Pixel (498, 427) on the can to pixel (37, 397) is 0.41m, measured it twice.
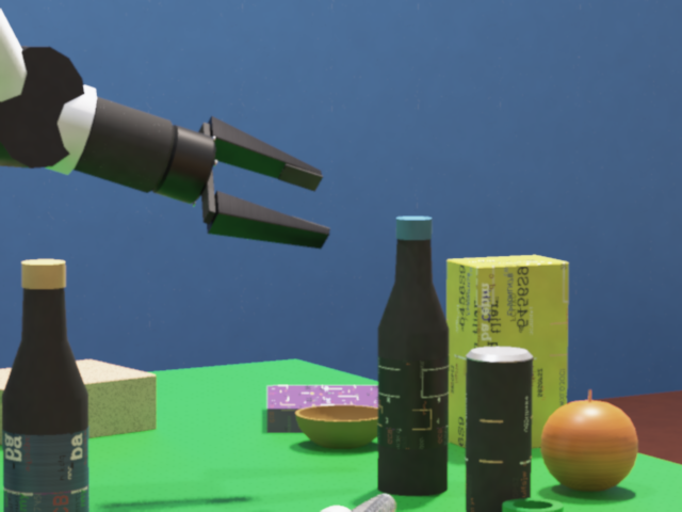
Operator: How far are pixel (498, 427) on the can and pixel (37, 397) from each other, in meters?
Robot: 0.41m
